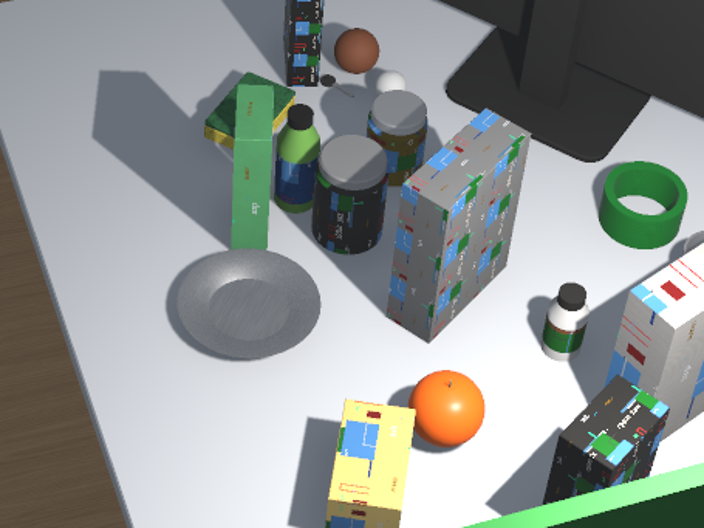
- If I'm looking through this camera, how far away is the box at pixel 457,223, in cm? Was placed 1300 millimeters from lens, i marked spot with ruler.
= 130
